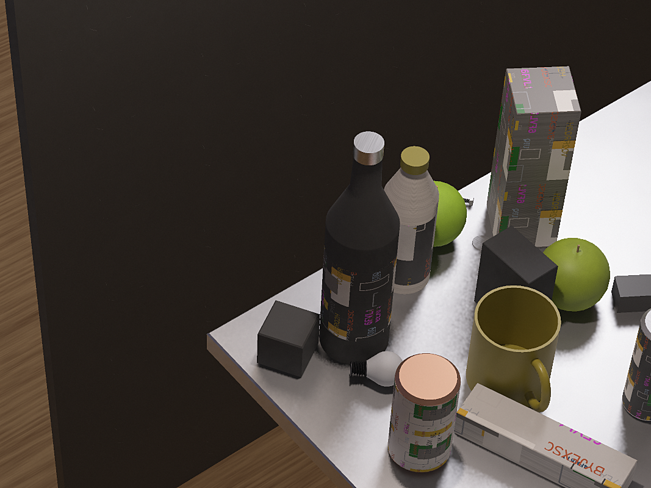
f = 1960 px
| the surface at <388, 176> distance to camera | 2.84m. |
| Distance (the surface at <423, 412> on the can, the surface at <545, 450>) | 0.15m. |
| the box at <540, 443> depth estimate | 2.01m. |
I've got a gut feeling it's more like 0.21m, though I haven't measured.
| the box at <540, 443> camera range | 2.01m. |
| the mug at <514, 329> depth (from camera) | 2.11m. |
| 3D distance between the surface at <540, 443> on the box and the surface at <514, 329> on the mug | 0.16m. |
